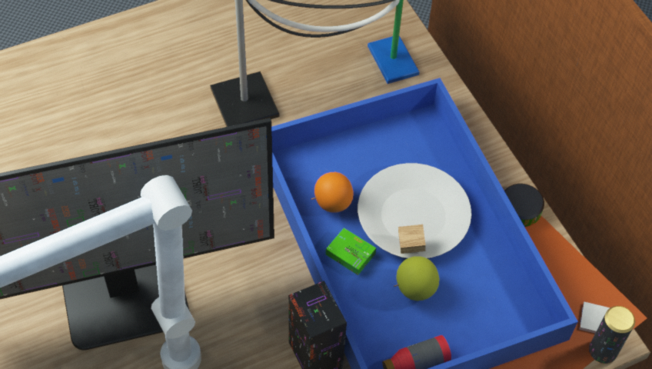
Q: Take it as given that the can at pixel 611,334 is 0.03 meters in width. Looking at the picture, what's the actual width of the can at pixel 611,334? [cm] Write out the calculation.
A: Actual size = 3.0 cm (given)
There's nothing to calculate: the width is 3.0 cm.
